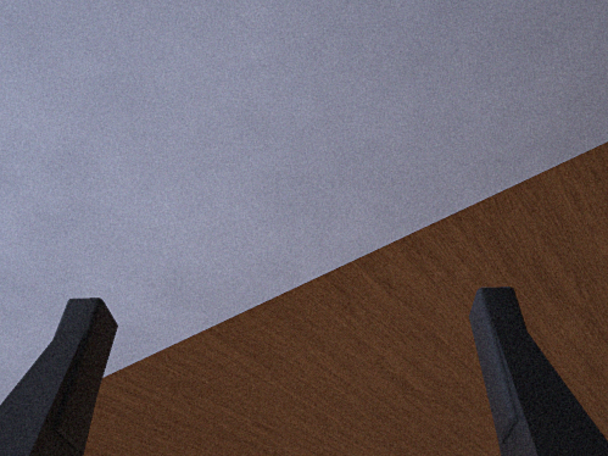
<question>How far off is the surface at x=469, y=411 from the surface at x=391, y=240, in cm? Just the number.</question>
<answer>228.3</answer>
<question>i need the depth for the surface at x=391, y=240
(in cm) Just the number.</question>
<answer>37.5</answer>
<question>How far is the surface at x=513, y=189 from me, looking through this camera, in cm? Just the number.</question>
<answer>139</answer>
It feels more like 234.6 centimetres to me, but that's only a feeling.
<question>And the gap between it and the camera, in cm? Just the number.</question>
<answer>139</answer>
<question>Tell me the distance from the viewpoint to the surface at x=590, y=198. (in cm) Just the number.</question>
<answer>140.4</answer>
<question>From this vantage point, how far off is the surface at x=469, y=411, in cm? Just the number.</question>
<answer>237.3</answer>
